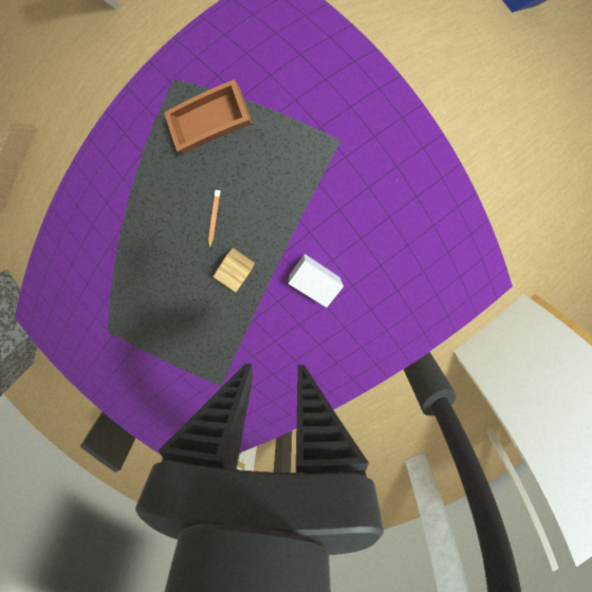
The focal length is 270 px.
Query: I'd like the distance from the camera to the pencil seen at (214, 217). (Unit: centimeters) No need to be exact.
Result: 38 centimetres
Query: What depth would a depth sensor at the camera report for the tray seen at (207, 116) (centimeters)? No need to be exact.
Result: 32 centimetres
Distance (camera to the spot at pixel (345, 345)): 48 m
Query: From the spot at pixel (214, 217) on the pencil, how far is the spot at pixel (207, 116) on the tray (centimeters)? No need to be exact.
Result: 16 centimetres
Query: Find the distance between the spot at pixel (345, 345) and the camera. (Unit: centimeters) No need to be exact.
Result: It looks closer to 48 centimetres, so I'd double-check that 48 m.
